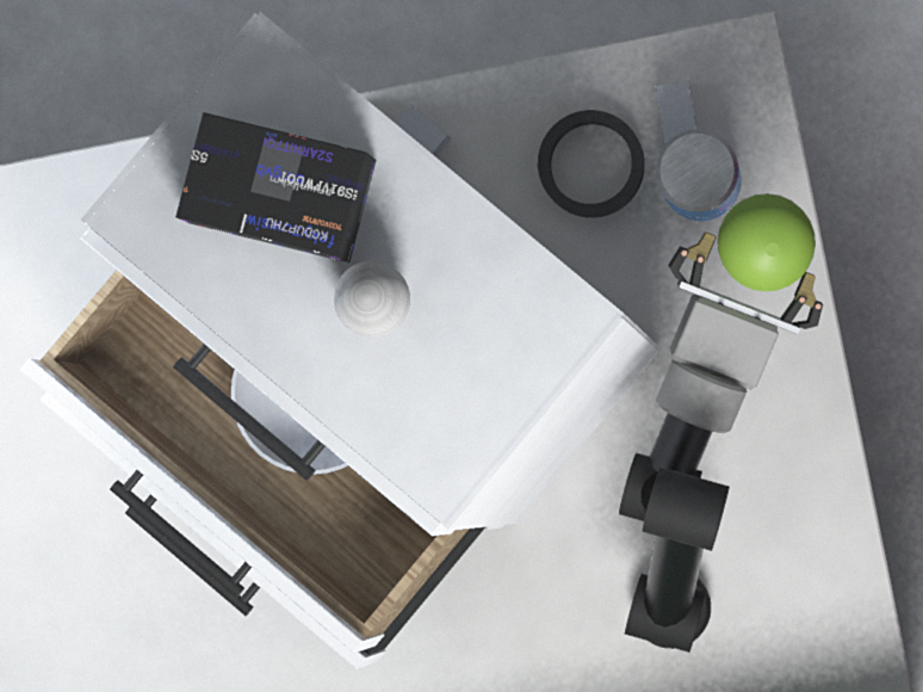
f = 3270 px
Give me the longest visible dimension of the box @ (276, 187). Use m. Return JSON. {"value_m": 0.13}
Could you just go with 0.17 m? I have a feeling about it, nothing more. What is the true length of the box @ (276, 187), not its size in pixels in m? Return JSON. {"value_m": 0.13}
